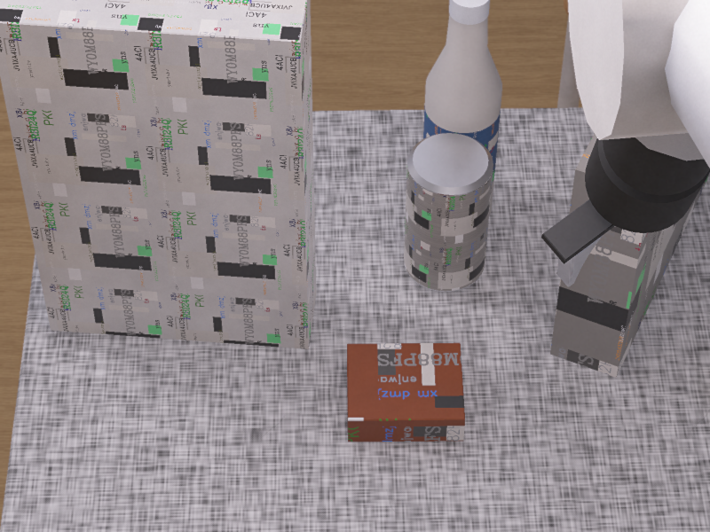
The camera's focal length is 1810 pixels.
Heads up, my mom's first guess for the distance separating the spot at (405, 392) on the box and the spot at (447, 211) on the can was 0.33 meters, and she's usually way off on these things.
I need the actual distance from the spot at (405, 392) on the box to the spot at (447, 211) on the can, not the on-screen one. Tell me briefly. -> They're about 0.14 meters apart.
